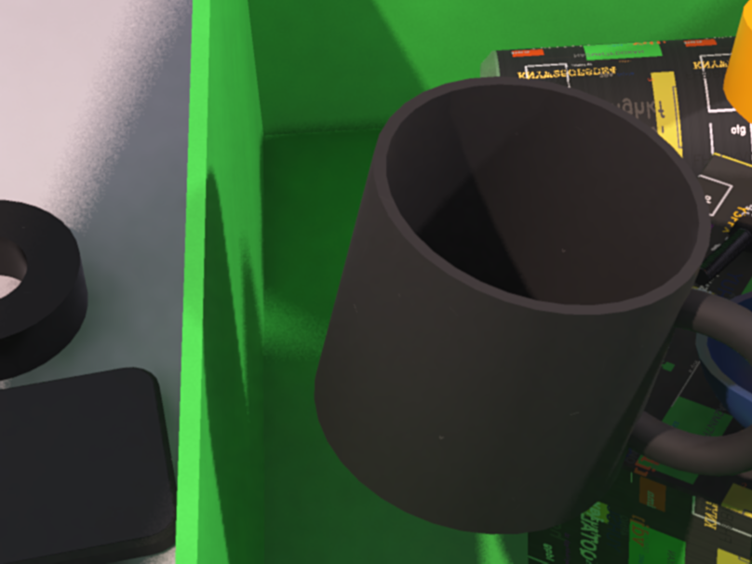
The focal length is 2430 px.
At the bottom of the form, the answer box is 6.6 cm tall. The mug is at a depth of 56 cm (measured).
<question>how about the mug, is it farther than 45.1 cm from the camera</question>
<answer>yes</answer>
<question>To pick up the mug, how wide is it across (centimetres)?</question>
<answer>10.3</answer>
